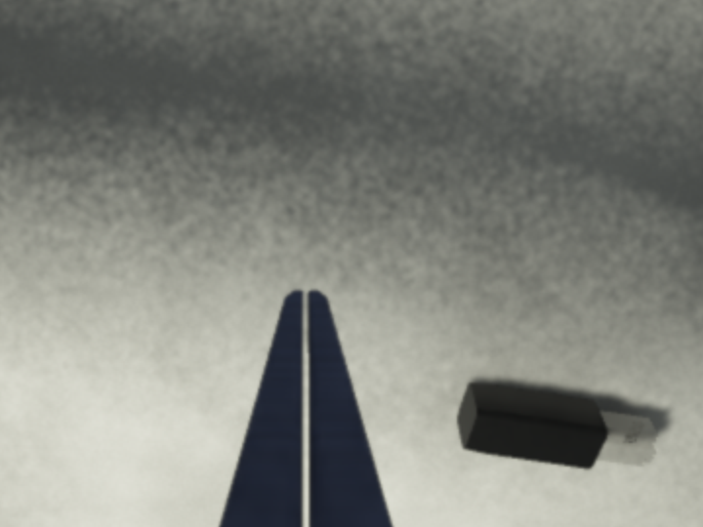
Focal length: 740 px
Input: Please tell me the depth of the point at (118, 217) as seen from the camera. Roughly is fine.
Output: approximately 18 centimetres
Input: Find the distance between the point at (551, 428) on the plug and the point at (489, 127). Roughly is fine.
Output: approximately 8 centimetres
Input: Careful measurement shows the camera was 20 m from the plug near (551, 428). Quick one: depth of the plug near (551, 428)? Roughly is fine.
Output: That 20 m doesn't fit this picture. I'd estimate 20 centimetres.
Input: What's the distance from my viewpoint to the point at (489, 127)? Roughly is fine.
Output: approximately 17 centimetres
